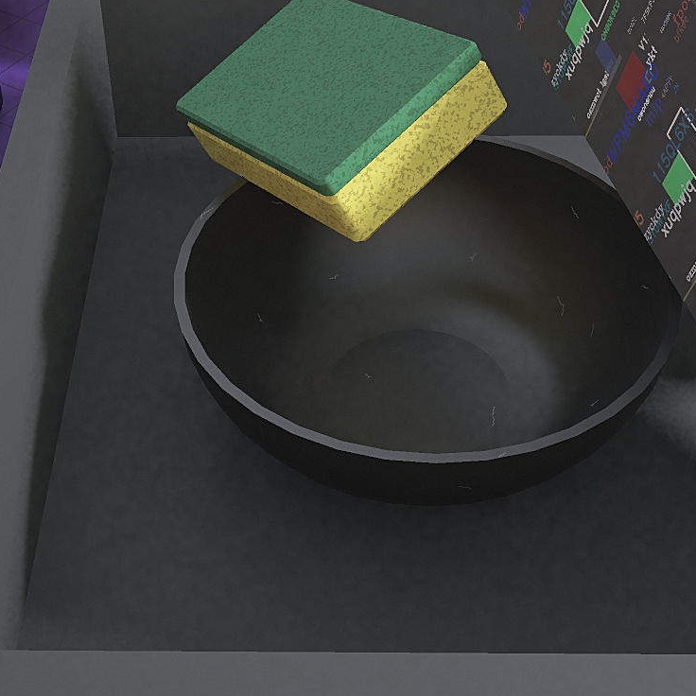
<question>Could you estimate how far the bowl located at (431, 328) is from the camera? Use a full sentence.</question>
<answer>The distance between the lens and the bowl located at (431, 328) is 17.6 in.</answer>
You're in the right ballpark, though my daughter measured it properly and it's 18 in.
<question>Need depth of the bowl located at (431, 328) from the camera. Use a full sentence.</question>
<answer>Along the camera's viewing axis, the bowl located at (431, 328) is 18 in out.</answer>
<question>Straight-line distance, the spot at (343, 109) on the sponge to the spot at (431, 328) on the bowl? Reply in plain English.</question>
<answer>Straight-line distance, the spot at (343, 109) on the sponge to the spot at (431, 328) on the bowl: 3.7 in.</answer>
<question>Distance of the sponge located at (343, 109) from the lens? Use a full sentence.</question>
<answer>The z-distance from the camera to the sponge located at (343, 109) is 15.4 in.</answer>
